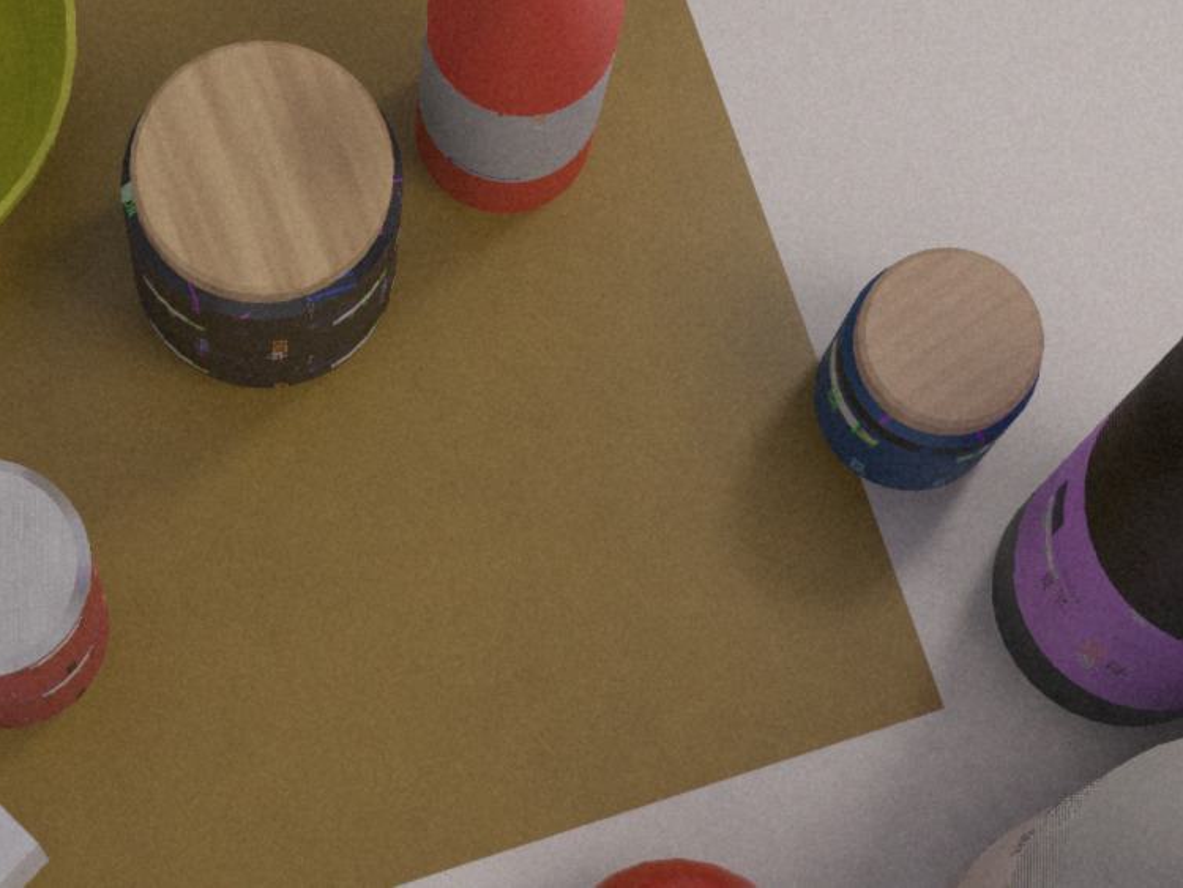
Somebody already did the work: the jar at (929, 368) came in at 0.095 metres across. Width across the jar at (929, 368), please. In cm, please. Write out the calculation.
True span = 9.5 cm (given)
There's nothing to calculate: the width is 9.5 cm.
